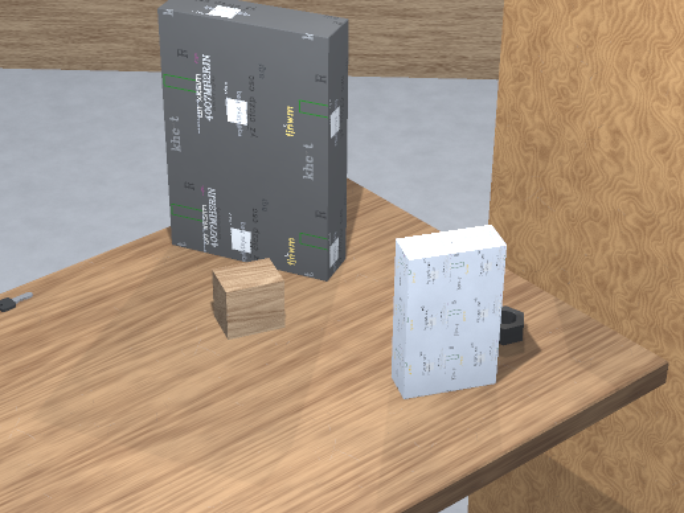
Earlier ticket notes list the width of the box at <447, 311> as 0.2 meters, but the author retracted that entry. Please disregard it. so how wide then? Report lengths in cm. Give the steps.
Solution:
Distance ~ 148.0 cm
Endpoints: (393, 310), (500, 313)
Size in the image = sqrt((500 - 393)**2 + (313 - 310)**2) = 107 px
Focal length ~ 1540 px
Actual size = distance * size in the image / focal length = 148.0 * 107 / 1540 = 10.3 cm
